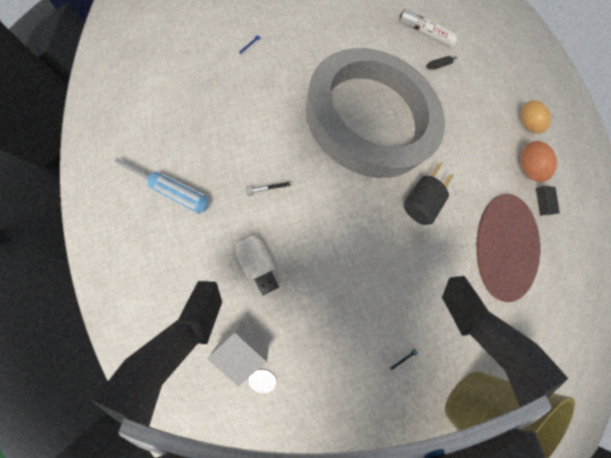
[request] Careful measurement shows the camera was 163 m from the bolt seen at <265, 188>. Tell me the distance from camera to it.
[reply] That 163 m doesn't fit this picture. I'd estimate 163 millimetres.
